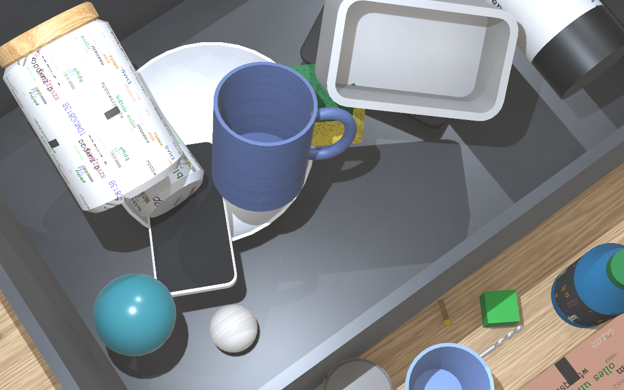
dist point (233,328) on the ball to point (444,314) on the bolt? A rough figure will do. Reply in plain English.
The distance is about 19 cm.
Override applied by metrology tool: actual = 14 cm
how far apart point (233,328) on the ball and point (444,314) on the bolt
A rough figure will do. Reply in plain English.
14 cm, going by the figure you gave.
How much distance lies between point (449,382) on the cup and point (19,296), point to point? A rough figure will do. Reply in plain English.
28 cm
